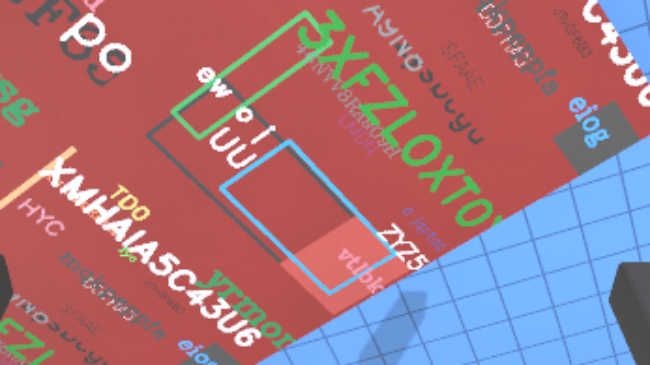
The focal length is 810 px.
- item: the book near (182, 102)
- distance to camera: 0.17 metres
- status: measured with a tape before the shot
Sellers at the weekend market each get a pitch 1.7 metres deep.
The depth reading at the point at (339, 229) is 0.189 metres.
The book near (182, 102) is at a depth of 0.17 metres.
